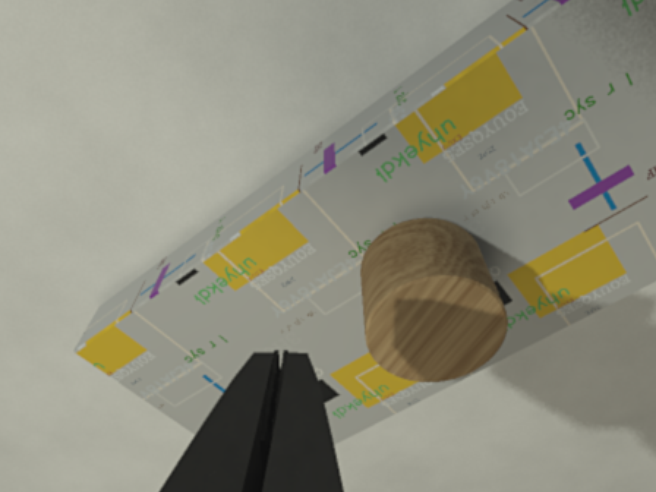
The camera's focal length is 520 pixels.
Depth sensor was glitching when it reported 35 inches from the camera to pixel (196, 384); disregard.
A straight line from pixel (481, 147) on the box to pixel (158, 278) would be 4.5 inches long.
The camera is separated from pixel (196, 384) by 7.7 inches.
